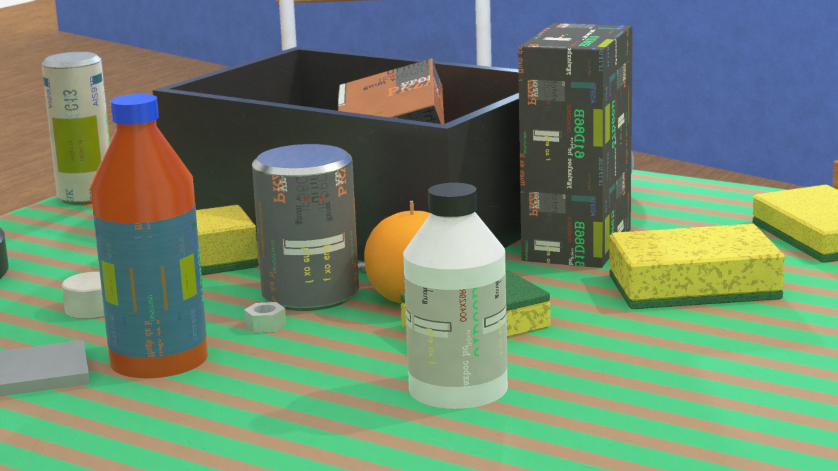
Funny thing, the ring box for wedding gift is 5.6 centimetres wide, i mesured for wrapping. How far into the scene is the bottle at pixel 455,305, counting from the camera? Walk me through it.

Physical size ~ 6.3 cm
Edge pixels: (405, 296), (505, 294)
Size in the image = sqrt((505 - 405)**2 + (296 - 294)**2) = 100 px
Focal length ~ 1520 px
Distance from the camera = focal length * physical size / size in the image = 1520 * 6.3 / 100 = 95.8 cm
